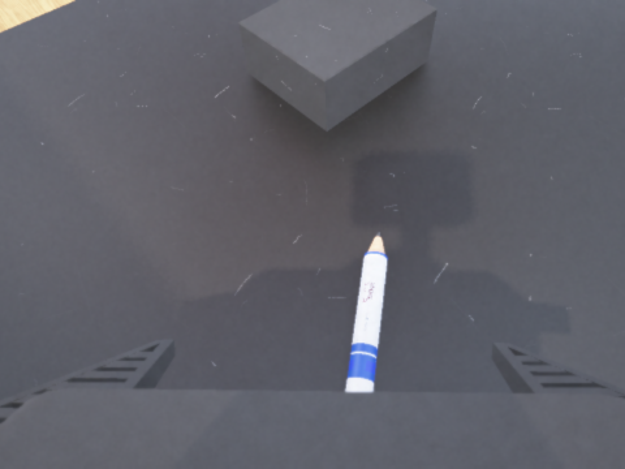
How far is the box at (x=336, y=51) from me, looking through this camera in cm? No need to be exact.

Its depth is about 24 cm.

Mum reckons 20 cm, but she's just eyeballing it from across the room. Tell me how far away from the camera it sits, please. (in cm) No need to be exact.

I'd estimate 24 cm.

